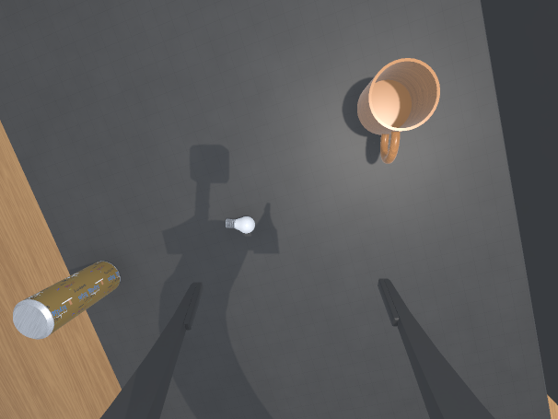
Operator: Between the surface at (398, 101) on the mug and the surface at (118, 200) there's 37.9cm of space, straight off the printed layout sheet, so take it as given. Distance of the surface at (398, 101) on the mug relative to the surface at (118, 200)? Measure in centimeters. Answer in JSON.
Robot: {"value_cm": 37.9}
